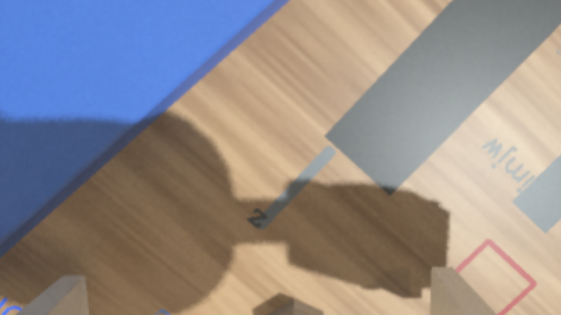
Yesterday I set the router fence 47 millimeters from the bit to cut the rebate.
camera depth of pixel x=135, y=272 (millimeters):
118
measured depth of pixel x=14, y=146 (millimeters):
90
